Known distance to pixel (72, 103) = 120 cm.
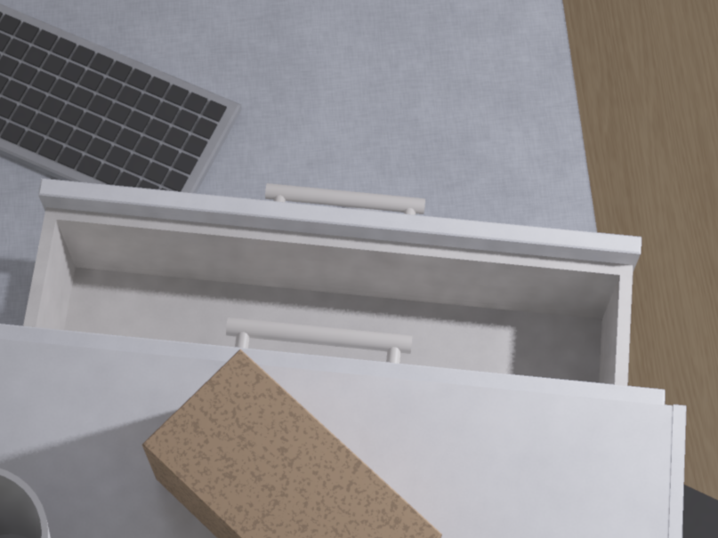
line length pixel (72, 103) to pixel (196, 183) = 10.9 cm
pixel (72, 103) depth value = 120 cm
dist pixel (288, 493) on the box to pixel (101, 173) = 55.8 cm
